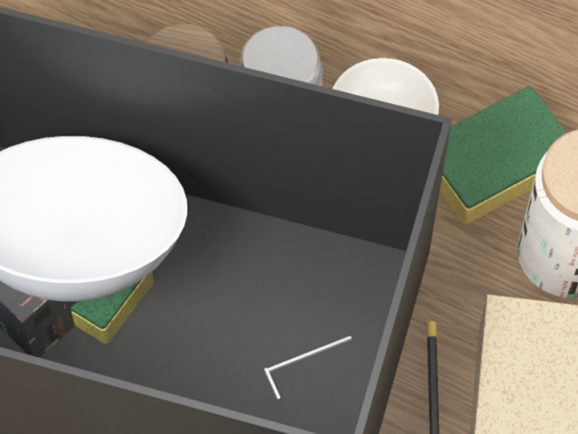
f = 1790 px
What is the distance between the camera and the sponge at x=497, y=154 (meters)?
1.47 meters

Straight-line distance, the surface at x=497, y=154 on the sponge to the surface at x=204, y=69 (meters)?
0.29 meters

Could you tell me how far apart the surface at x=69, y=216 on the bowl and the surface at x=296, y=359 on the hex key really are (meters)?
0.21 meters

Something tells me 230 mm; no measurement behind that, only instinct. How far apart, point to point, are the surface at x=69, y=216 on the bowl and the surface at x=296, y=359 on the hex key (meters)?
0.21 meters

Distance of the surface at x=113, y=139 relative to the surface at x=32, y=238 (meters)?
0.12 meters

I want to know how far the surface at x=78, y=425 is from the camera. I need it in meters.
1.28 meters

